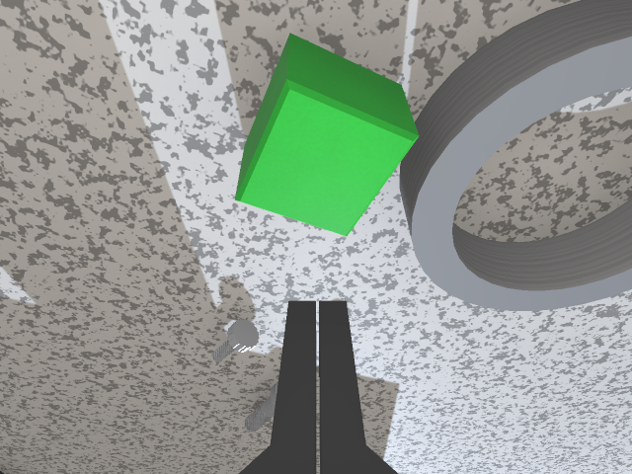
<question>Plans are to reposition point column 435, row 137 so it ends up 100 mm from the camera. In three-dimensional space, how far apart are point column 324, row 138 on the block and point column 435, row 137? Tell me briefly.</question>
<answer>About 34 mm apart.</answer>
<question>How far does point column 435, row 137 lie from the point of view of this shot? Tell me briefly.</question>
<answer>117 mm.</answer>
